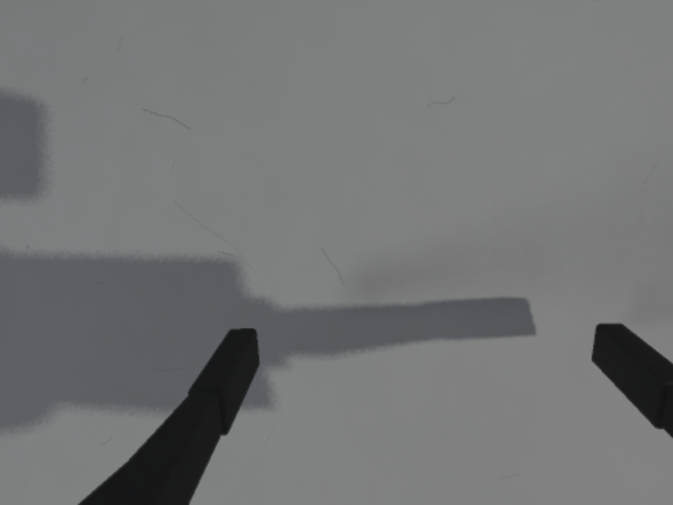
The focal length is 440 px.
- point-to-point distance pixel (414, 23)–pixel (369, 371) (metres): 0.126
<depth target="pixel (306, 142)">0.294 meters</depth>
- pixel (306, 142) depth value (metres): 0.294
